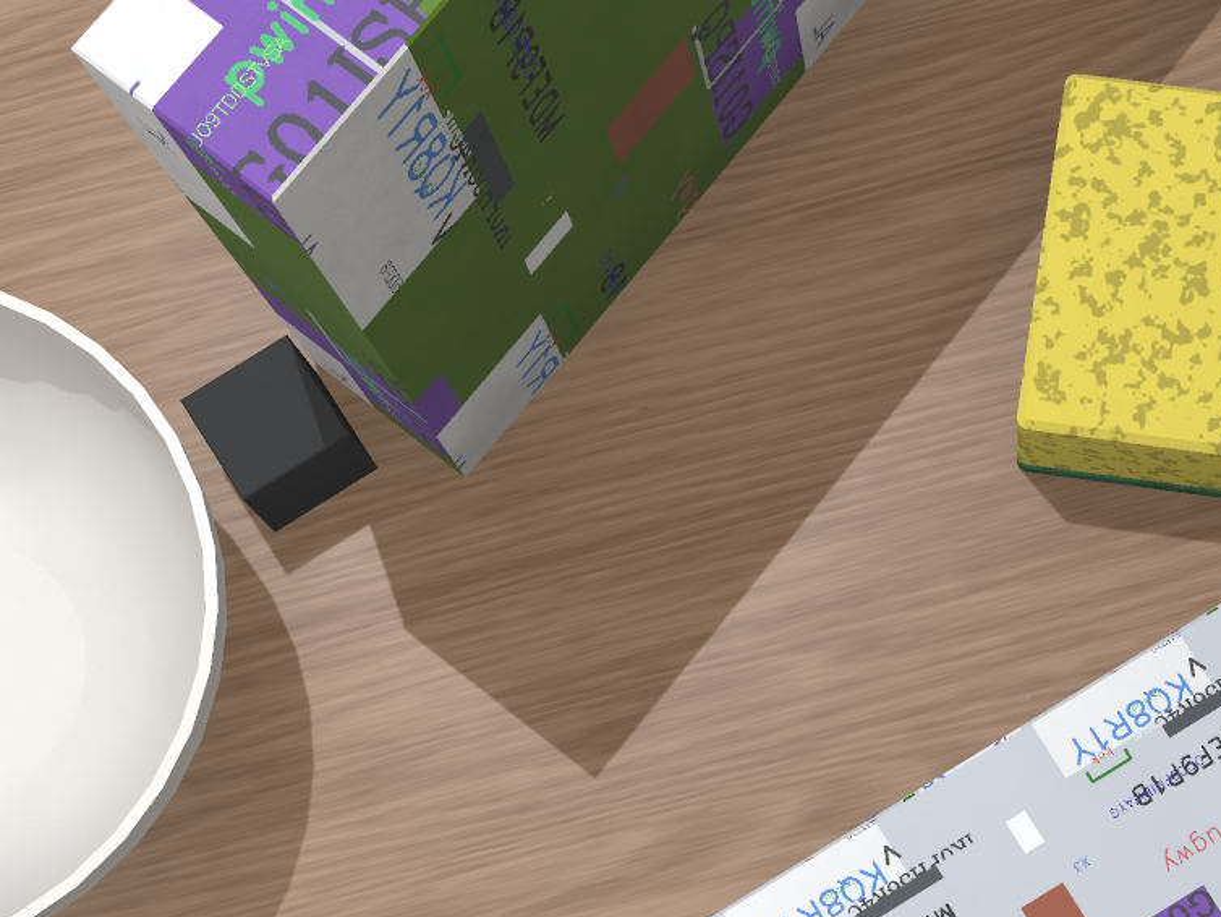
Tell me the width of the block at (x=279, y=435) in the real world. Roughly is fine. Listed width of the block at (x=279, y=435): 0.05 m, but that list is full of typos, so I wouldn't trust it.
0.03 m
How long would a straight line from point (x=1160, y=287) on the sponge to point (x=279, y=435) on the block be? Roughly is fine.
0.23 m
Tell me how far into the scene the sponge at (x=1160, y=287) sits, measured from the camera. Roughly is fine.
0.69 m
